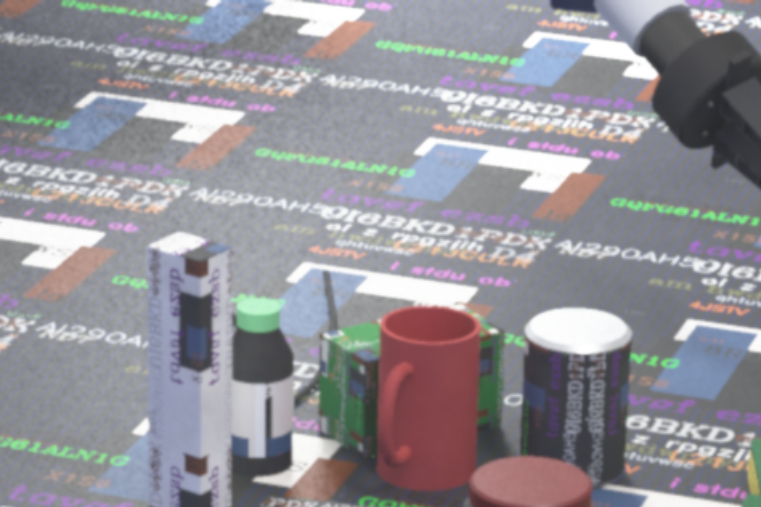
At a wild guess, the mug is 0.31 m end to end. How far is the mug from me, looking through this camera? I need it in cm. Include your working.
Physical size ≈ 12.9 cm
Edges: (426, 490), (430, 307)
Size in pixels = √((430 − 426)² + (490 − 307)²) = 183 px
Focal length ≈ 3840 px
Distance from the camera = focal length × physical size ÷ size in pixels = 3840 × 12.9 ÷ 183 = 270.7 cm
